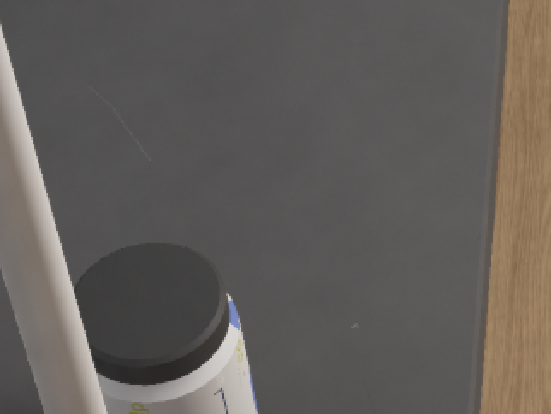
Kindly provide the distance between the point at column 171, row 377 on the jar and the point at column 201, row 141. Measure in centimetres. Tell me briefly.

About 21.4 centimeters.

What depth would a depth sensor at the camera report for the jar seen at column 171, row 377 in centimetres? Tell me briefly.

Depth: 99.8 centimeters.

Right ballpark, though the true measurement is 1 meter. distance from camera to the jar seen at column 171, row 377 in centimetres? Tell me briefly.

100 centimeters, as you mentioned.

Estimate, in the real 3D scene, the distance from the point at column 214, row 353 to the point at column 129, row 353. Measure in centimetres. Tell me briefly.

Straight line: 3.3 centimeters.

